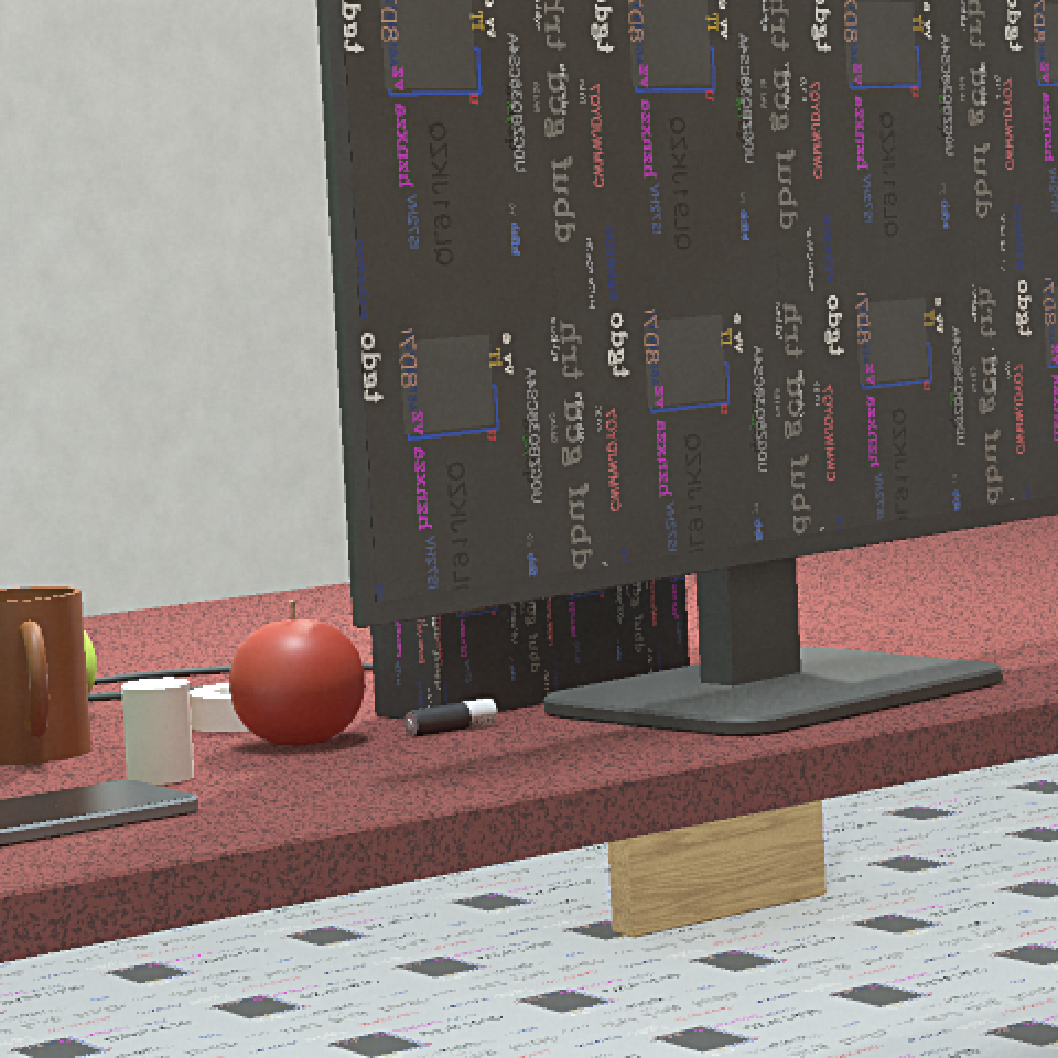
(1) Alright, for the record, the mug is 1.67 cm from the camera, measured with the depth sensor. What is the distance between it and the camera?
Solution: About 1.67 metres, going by the photo. Is 1.67 cm a typo?
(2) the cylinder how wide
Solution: approximately 0.03 metres
